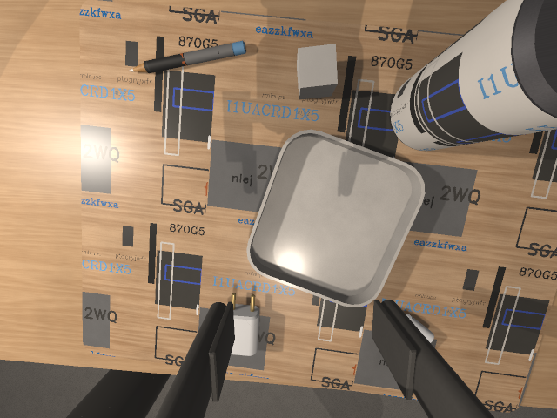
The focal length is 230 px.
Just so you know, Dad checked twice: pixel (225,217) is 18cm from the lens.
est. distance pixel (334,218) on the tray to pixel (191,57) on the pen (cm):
14.9
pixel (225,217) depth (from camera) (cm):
18
